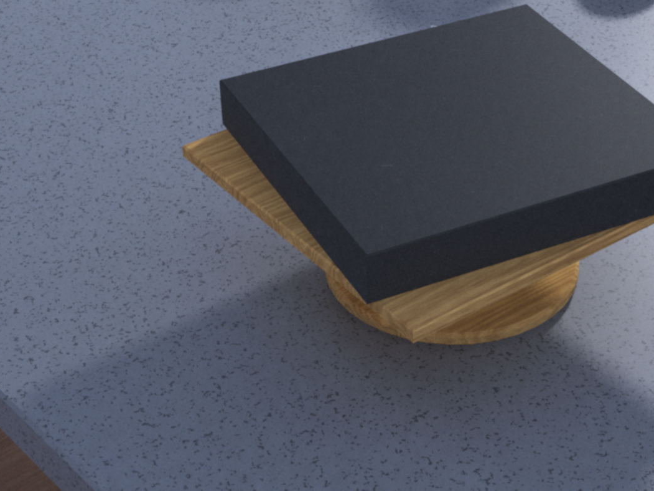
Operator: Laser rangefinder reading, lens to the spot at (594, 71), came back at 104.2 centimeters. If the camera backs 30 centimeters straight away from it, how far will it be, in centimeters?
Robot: That comes to 134.2 centimeters.
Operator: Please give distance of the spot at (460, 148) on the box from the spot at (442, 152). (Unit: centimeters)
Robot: The spot at (460, 148) on the box and the spot at (442, 152) are 1.3 centimeters apart.
